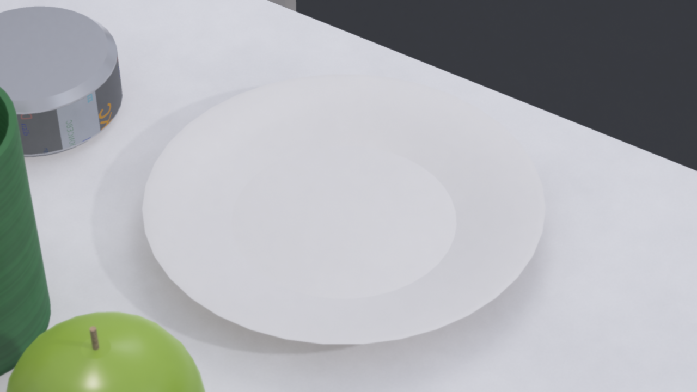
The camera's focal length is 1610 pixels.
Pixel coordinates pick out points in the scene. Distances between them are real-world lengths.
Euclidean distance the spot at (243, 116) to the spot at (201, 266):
10.4 centimeters
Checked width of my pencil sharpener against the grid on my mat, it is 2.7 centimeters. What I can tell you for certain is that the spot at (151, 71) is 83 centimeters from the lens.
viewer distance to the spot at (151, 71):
83 centimeters
